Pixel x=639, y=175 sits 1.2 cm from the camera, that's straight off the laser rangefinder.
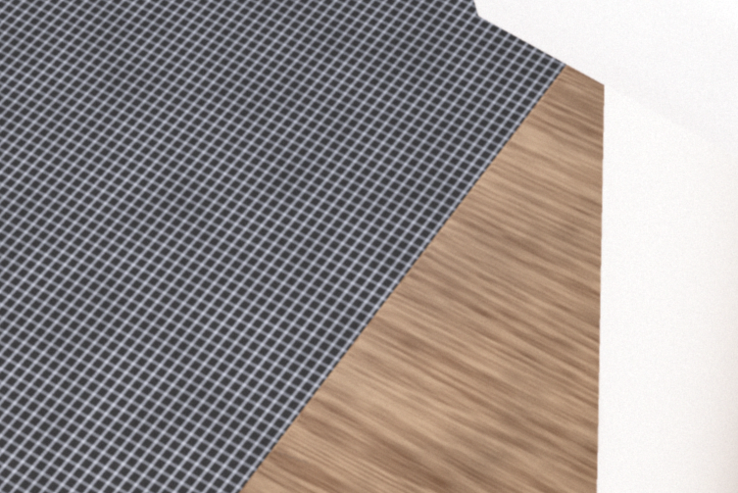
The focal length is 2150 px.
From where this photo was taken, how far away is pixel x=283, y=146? 228.9 cm.
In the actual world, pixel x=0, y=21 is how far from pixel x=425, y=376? 150 cm.
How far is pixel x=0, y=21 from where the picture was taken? 241.4 cm.
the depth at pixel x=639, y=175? I think there's been a mix-up: it looks like 46 cm, not 1.2 cm.
